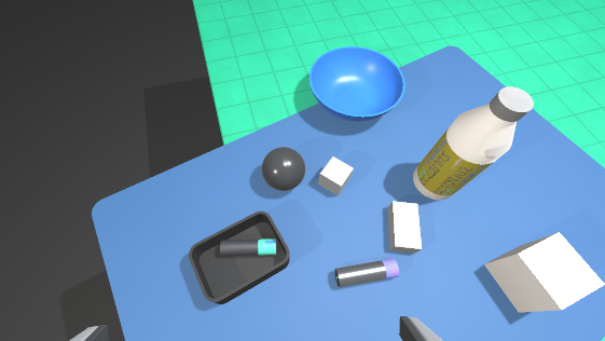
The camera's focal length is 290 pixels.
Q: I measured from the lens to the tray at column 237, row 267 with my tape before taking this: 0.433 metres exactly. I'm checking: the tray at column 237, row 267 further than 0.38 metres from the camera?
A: yes
